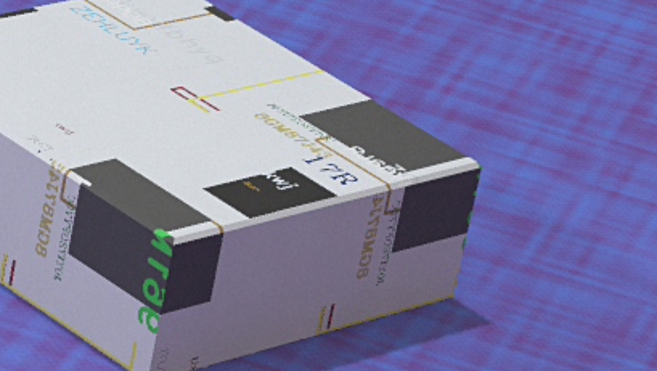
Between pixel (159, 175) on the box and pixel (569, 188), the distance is 11.9 centimetres.
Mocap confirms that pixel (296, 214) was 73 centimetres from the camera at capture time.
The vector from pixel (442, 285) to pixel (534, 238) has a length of 3.9 centimetres.
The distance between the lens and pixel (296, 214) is 73 centimetres.
